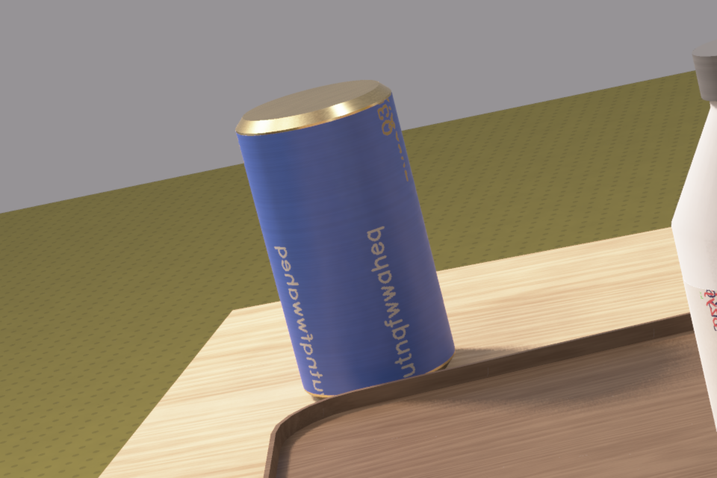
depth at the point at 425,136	5458 millimetres
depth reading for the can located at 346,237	930 millimetres
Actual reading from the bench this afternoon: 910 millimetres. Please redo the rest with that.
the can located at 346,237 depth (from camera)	910 millimetres
